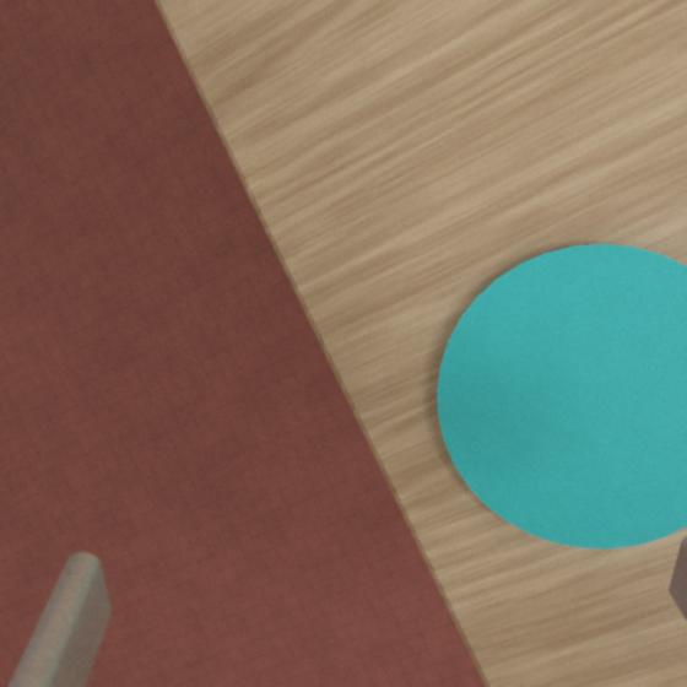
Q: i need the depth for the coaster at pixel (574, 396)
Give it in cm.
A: 19.9 cm, roughly.
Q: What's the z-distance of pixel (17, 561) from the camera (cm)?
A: 135.9 cm, roughly.
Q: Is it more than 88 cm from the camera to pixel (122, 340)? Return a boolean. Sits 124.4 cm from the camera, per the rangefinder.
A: True
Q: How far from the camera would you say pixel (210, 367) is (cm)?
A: That's 121.4 cm.
